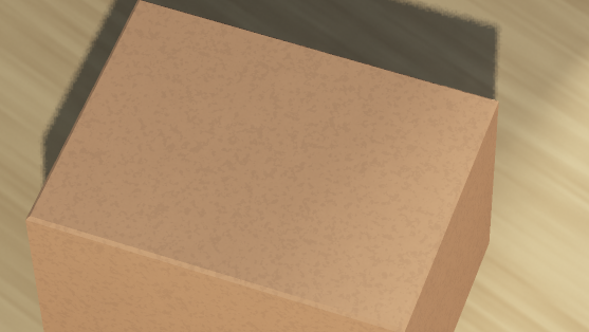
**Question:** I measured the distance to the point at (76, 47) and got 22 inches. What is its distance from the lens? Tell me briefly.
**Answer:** Based on your figure, 22 inches.

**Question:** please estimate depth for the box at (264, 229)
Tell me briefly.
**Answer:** 18.9 inches from the camera.

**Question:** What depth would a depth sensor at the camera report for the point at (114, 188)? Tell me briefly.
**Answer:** 19.1 inches.

